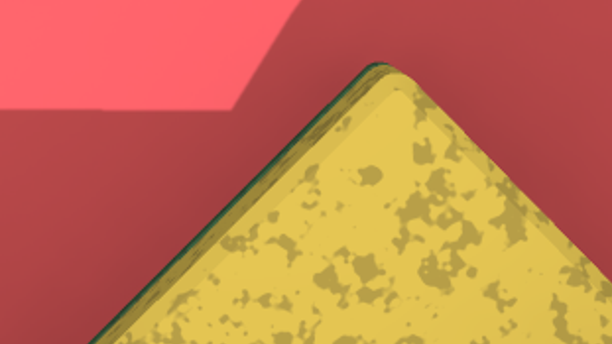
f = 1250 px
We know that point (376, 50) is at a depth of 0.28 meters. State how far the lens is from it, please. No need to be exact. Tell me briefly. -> The distance from the camera to point (376, 50) is 0.28 meters.
